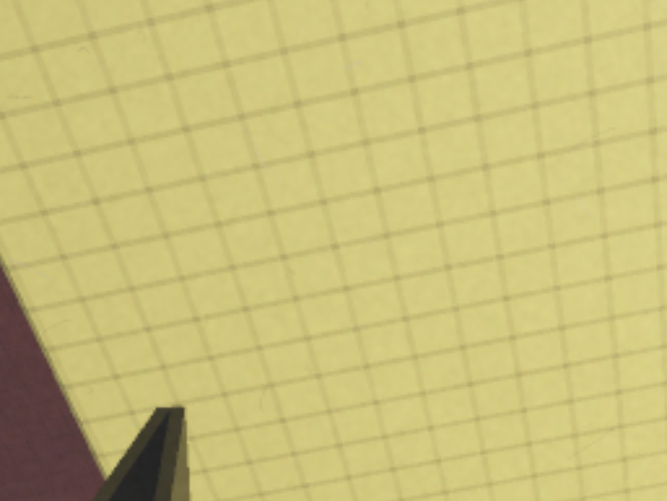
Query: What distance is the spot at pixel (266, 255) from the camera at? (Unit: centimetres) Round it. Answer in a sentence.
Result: The camera is 26 cm from the spot at pixel (266, 255).
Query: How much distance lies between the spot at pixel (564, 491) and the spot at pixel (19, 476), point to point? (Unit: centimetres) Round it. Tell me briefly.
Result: Around 108 cm.
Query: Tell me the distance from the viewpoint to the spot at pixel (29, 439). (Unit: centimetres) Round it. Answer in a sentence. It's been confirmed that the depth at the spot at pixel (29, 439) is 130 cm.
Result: The depth is 130 cm.
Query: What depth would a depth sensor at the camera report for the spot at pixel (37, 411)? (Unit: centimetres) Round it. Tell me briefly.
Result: Depth: 128 cm.
